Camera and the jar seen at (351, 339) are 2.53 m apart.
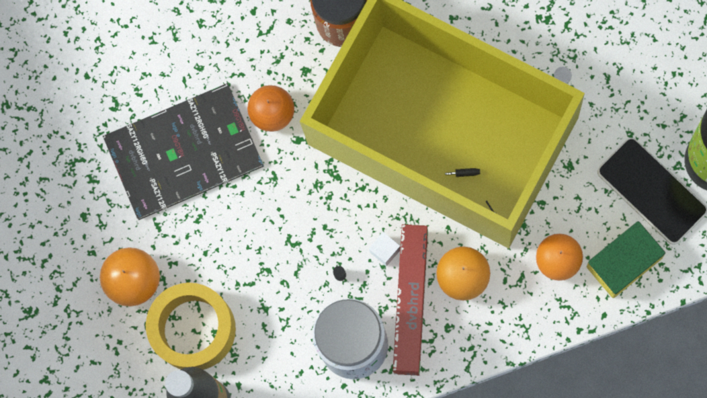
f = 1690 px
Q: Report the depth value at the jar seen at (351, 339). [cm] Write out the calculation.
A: Distance = 253.0 cm (your figure)
No estimate is needed, so the answer is 253.0 cm.
